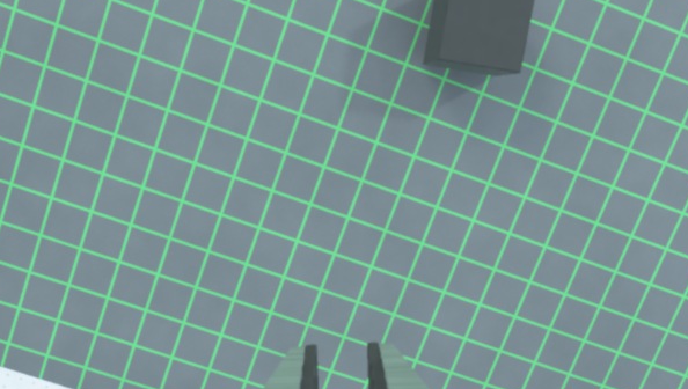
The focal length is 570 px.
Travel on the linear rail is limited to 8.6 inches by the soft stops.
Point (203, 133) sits 8.7 inches from the camera.
